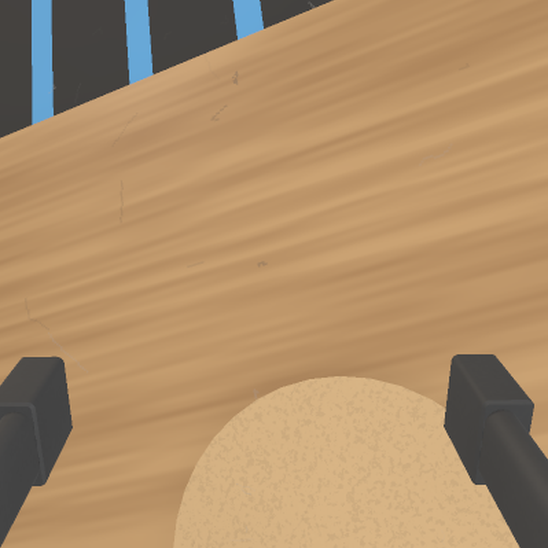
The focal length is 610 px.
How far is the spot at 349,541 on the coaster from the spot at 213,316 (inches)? 2.8 inches
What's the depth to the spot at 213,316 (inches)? 7 inches
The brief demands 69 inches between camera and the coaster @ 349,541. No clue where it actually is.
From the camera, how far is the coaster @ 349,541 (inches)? 5.9 inches
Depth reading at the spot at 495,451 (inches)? 3.9 inches
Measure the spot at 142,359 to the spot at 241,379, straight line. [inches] 1.3 inches
